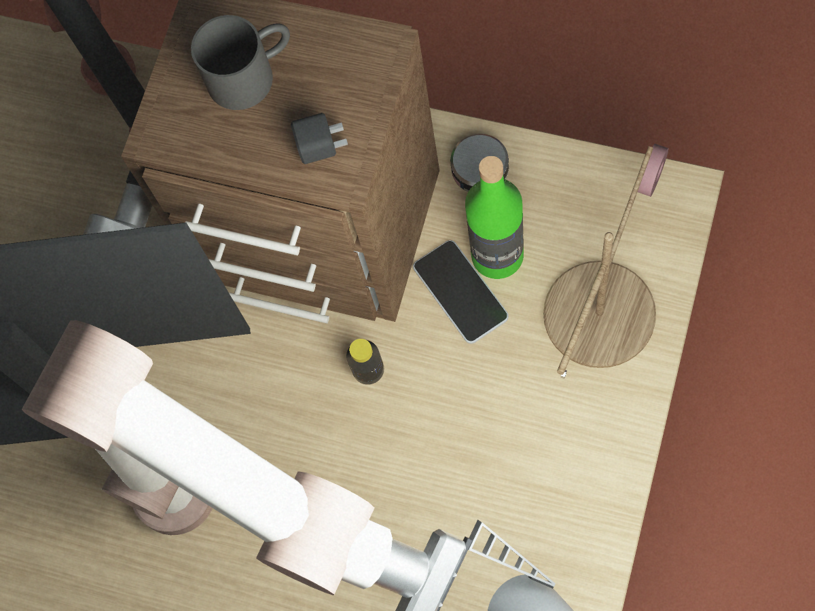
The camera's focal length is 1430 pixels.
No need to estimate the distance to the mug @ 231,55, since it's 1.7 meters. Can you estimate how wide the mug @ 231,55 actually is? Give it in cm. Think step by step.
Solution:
Depth: about 170.0 cm, as given
Edges: (191, 55), (271, 69)
Apparent size = sqrt((271 - 191)^2 + (69 - 55)^2) = 81 px
True size = depth * apparent size / focal length = 170.0 * 81 / 1430 = 9.6 cm
